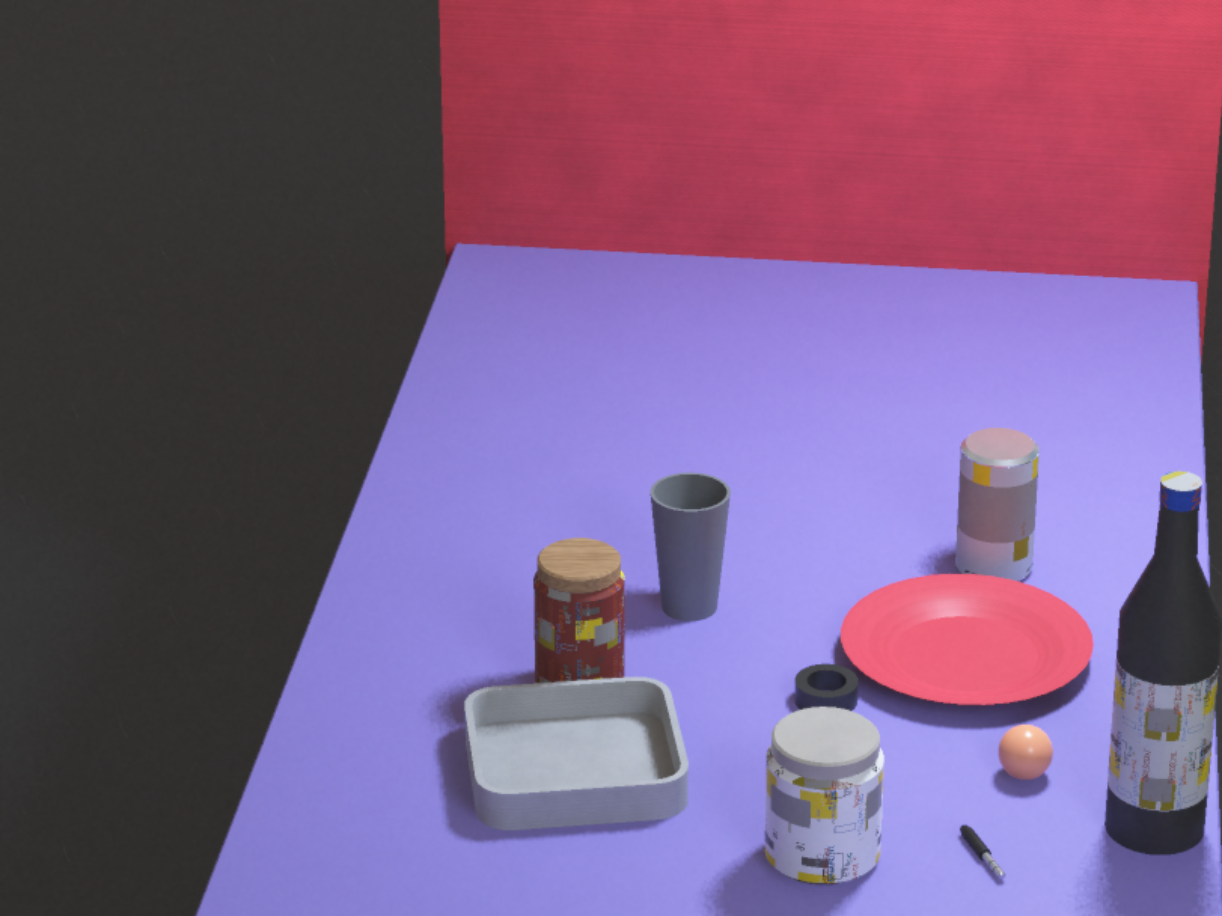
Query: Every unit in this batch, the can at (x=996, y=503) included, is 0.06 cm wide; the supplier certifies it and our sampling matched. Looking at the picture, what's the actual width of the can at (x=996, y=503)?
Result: Roughly 0.06 m. The 0.06 cm figure must have the wrong number or unit.
